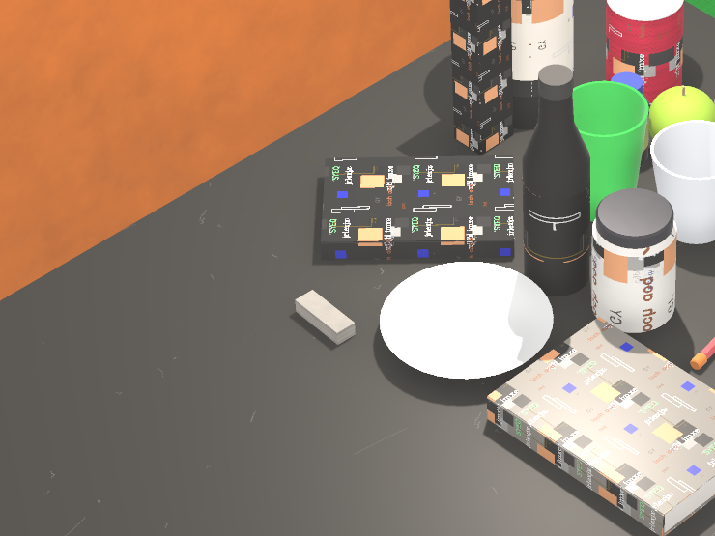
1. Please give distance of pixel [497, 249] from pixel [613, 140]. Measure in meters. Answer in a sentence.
I get 0.15 m.
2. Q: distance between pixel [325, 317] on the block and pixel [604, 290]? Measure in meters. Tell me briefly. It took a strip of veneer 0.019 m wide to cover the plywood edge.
About 0.25 m apart.
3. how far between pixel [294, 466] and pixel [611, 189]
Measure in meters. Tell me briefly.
Somewhere around 0.42 m.
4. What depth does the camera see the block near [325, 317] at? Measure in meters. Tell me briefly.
About 2.95 m.
